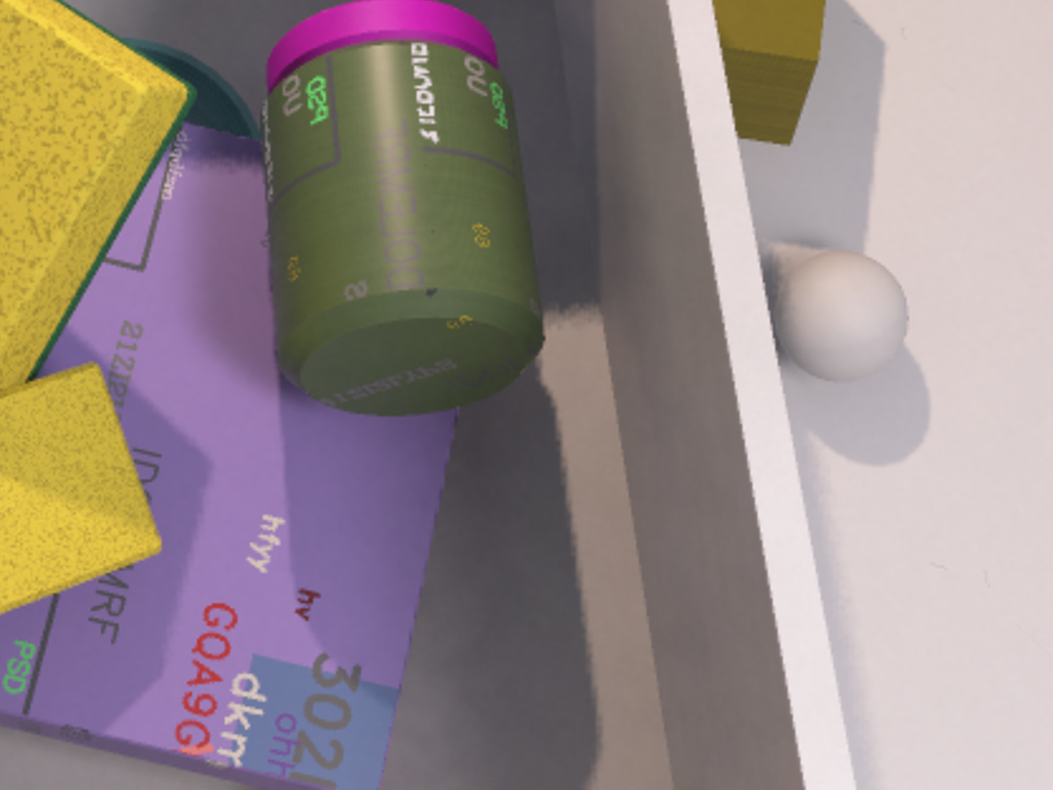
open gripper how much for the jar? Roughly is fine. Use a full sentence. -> The width of the jar is 3 inches.
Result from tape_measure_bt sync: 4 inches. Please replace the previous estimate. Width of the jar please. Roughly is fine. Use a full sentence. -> Measured across, the jar comes to 4 inches.
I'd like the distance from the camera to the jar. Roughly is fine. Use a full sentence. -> Seen from the camera, the jar lies at a depth of 37 inches.
